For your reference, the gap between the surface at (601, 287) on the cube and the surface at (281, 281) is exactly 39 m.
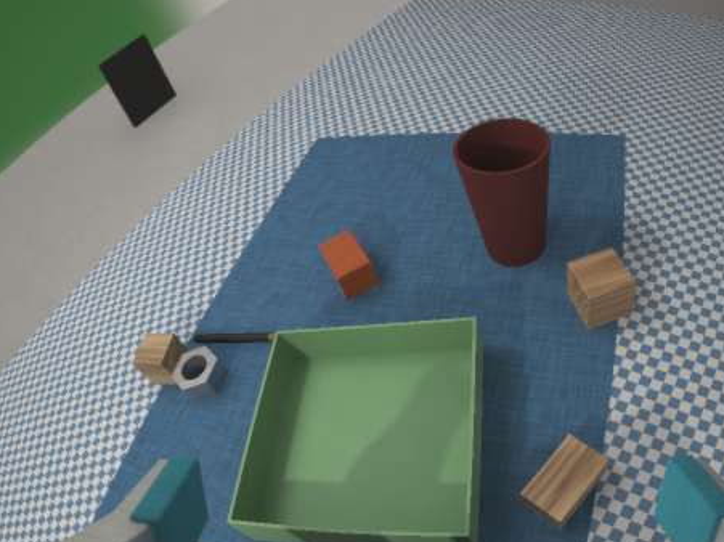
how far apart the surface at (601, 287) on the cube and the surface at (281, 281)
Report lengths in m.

It looks closer to 0.282 m, so I'd double-check that 39 m.

